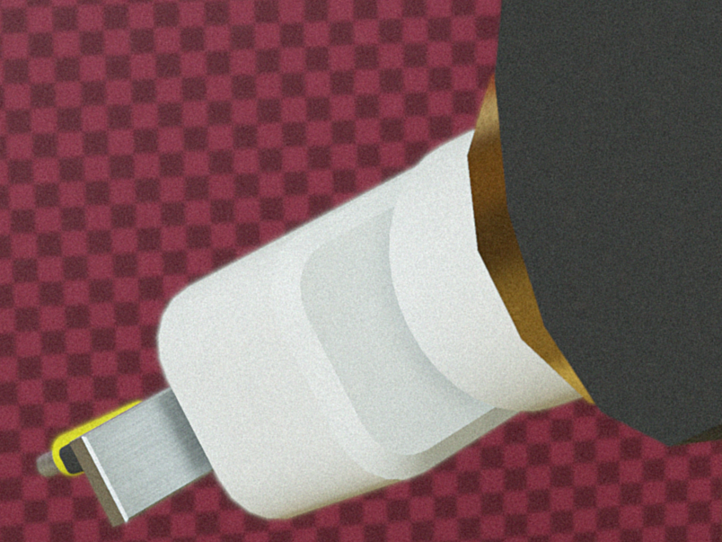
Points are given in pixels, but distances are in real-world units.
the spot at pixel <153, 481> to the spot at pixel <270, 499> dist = 2.2 centimetres
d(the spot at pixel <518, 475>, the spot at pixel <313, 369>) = 369.6 centimetres
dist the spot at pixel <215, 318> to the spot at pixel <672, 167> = 12.8 centimetres
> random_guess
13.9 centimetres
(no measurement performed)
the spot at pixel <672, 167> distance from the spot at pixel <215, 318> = 12.8 centimetres
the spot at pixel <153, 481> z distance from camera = 49 centimetres
